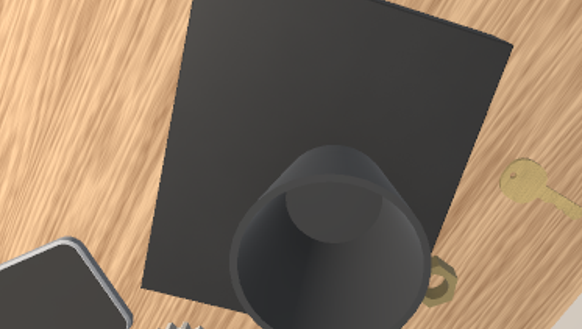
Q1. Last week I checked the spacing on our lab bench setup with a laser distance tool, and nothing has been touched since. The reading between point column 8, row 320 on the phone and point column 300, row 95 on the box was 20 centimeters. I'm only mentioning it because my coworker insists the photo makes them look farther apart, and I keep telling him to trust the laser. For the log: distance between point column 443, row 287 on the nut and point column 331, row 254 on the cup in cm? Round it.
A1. about 8 centimeters

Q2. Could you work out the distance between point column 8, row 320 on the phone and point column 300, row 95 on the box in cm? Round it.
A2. 20 centimeters

